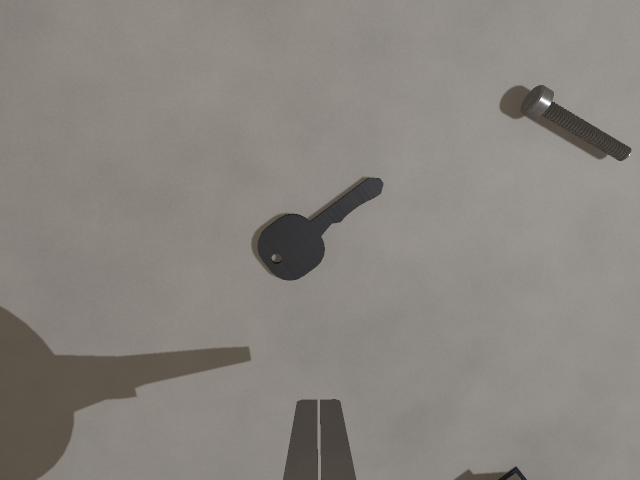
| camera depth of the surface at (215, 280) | 17.1 cm |
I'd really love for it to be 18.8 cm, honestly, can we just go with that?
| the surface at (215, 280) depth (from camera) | 17.1 cm |
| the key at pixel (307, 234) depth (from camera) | 16.7 cm |
